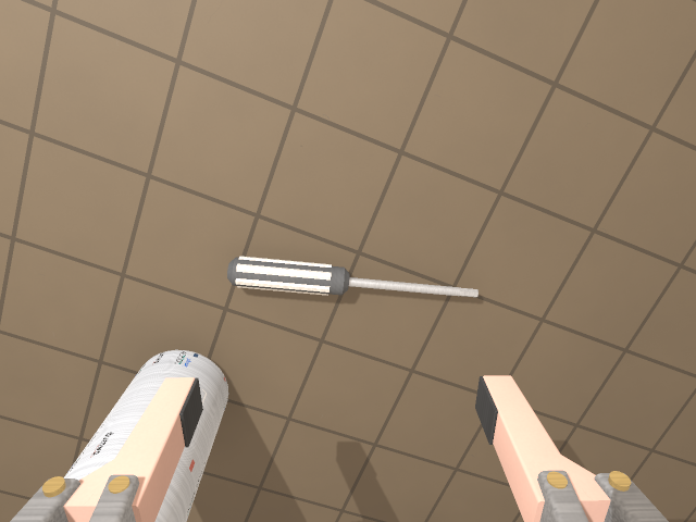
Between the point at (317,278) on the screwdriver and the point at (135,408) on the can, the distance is 0.104 metres.
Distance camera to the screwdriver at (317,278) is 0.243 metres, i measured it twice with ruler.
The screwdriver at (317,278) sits 0.243 metres from the camera.
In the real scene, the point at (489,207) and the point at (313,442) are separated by 0.178 metres, point to point.
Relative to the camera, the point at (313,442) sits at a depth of 0.295 metres.
